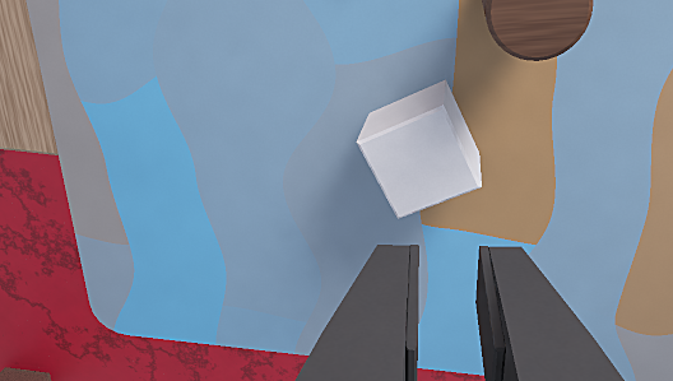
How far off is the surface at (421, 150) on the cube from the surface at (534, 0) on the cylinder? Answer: Approximately 7 centimeters.
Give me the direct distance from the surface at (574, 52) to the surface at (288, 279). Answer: Approximately 16.9 centimeters.
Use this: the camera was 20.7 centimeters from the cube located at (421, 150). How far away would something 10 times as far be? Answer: 207 centimeters.
